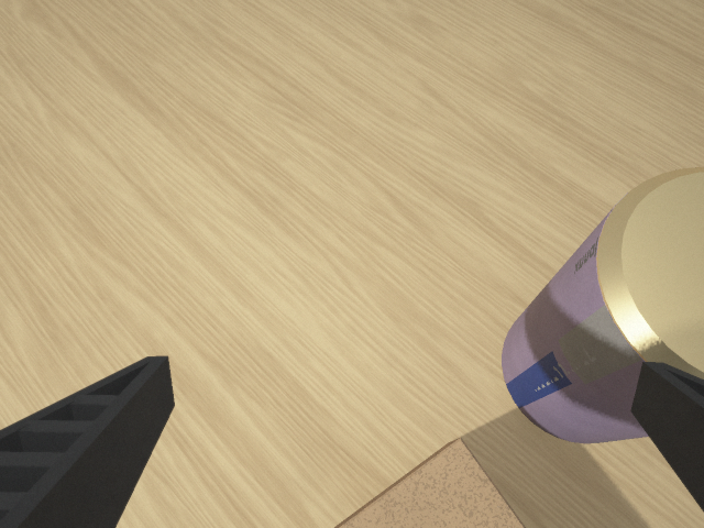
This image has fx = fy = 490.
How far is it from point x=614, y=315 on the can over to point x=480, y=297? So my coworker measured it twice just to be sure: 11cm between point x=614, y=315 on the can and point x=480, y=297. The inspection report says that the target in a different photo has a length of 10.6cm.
11cm
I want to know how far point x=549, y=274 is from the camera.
21.5cm
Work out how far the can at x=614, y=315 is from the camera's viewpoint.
10.3cm
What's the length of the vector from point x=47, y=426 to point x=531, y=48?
28.1cm
